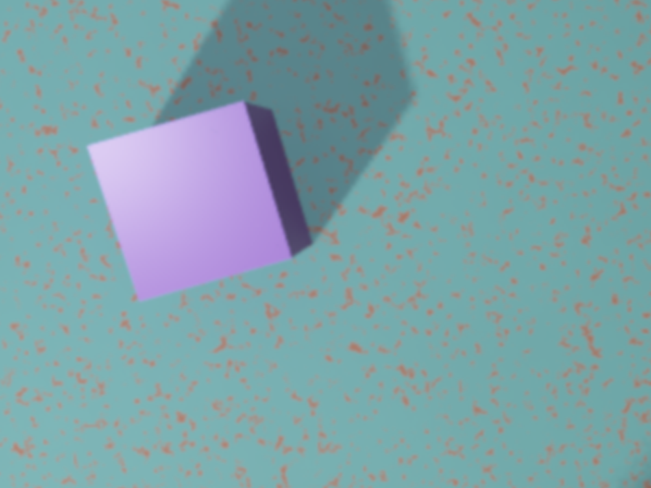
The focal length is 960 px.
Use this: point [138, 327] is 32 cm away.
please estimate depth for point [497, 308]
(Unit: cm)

30.5 cm

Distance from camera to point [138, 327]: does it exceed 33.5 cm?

no

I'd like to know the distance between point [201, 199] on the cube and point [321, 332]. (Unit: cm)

6.8 cm

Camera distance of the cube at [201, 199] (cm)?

26.9 cm

